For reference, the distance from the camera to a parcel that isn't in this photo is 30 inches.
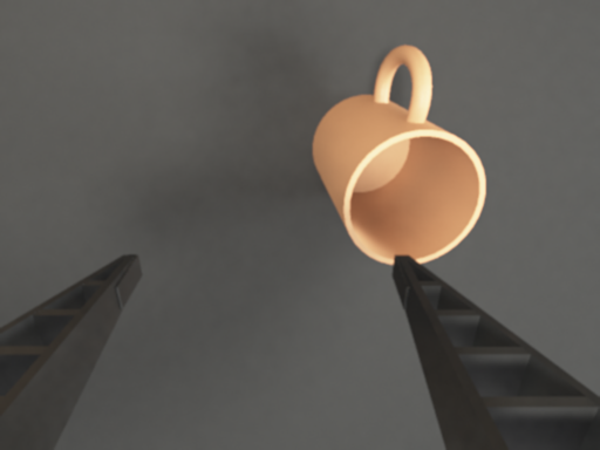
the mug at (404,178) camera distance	13 inches
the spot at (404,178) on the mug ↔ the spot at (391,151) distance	1 inch
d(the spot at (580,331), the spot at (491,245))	6 inches
